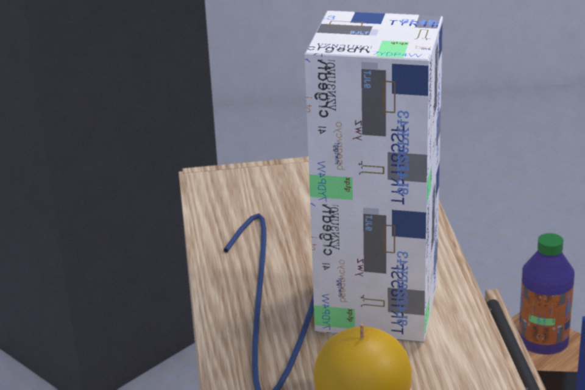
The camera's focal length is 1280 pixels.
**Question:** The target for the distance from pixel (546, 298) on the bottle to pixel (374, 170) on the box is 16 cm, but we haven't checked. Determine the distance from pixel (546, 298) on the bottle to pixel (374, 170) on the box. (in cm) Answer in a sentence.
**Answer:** That's roughly 76.1 cm.

